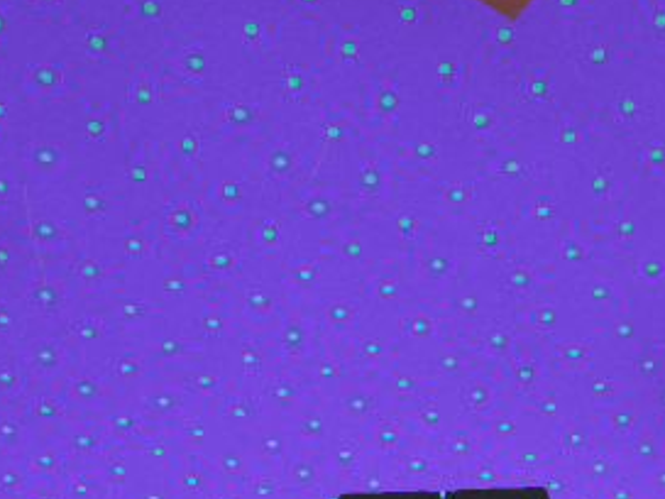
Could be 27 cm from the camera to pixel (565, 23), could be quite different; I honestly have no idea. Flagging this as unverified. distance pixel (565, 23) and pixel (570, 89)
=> 2.3 cm.
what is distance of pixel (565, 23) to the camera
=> 30.8 cm.
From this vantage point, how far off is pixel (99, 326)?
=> 39.6 cm.
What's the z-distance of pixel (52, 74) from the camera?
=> 33.3 cm.
